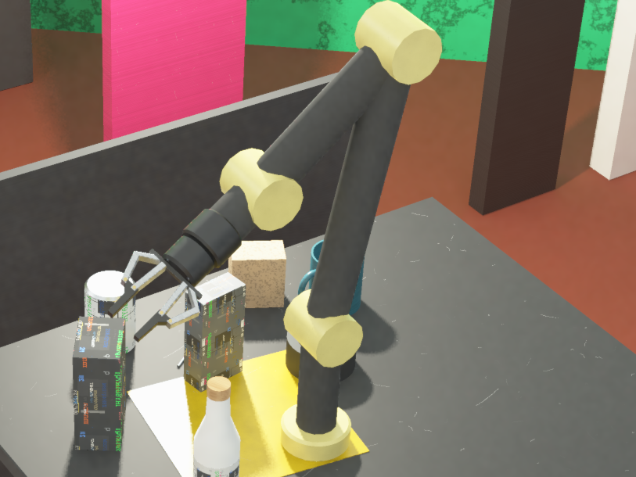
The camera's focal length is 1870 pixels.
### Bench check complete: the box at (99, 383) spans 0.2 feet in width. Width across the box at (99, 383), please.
0.2 feet

